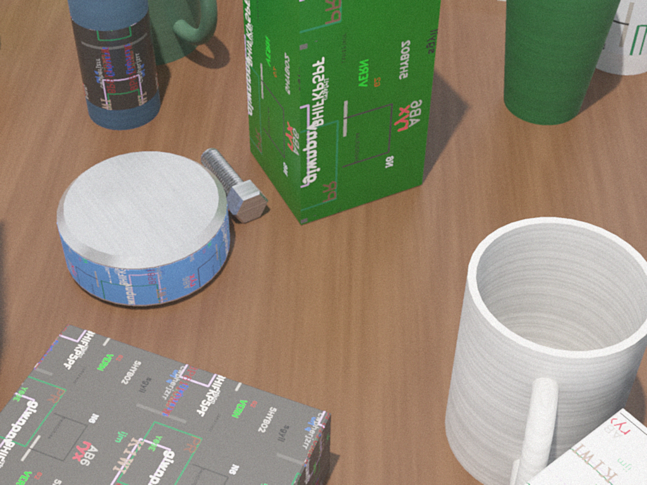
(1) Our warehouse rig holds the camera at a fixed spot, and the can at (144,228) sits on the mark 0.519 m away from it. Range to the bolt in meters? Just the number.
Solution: 0.564
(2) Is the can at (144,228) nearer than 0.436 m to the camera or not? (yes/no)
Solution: no
